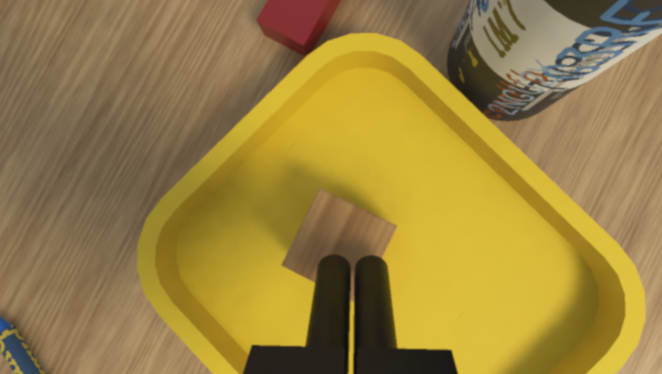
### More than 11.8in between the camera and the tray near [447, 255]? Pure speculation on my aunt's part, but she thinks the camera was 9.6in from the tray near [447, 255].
no

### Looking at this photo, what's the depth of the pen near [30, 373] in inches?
Around 8.3in.

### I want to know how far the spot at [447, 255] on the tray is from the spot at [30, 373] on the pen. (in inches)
I'd say 7.5in.

